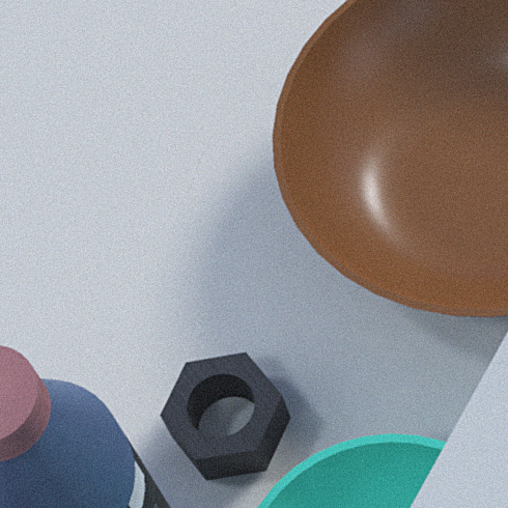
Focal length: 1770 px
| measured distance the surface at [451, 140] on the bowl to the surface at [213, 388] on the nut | 13.4 cm |
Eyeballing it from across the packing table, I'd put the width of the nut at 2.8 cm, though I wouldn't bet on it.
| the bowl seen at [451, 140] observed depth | 67.4 cm |
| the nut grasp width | 3.9 cm |
